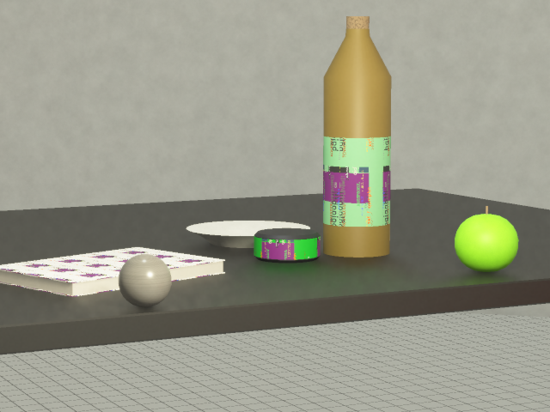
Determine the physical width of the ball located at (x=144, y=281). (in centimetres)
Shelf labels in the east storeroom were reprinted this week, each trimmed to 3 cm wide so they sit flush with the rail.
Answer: 6 cm
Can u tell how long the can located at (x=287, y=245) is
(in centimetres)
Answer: 8 cm
